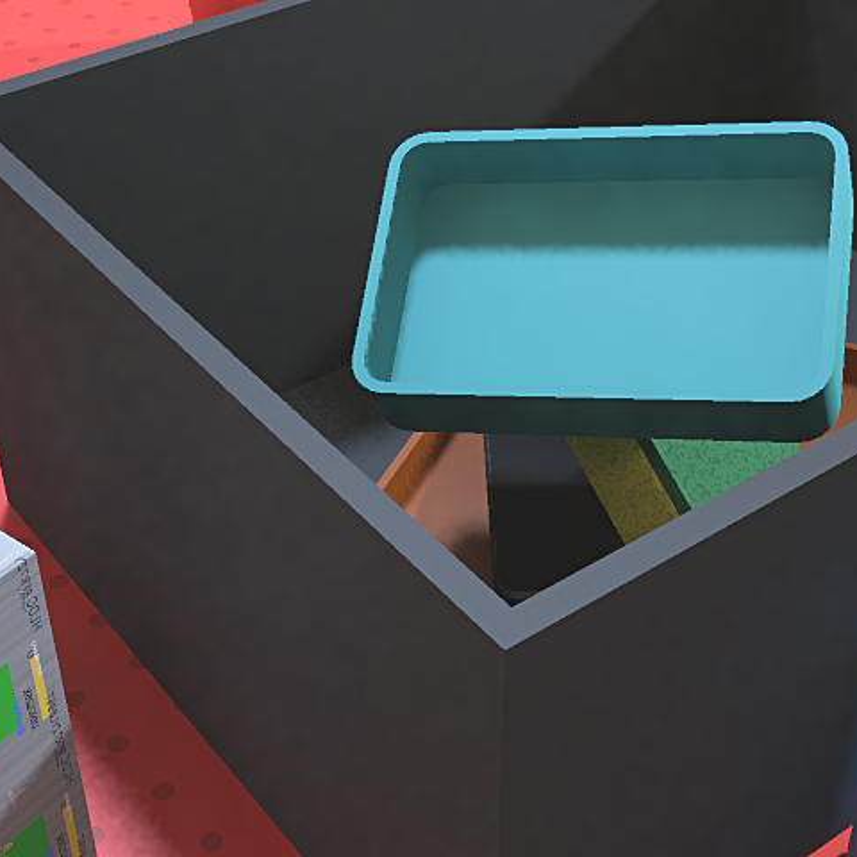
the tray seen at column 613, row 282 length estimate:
14.9 centimeters.
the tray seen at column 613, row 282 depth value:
54.1 centimeters.
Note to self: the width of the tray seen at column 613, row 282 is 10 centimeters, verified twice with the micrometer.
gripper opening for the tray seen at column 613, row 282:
10 centimeters.
